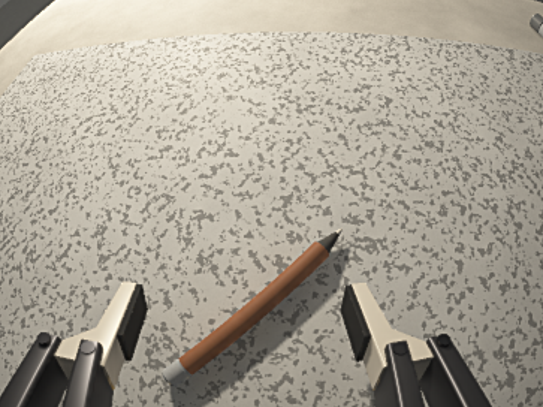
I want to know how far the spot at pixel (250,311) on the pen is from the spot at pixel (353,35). 0.208m
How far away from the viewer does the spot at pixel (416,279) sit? 0.14m
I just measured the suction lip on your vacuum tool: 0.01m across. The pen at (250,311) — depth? 0.133m
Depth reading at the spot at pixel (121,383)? 0.129m
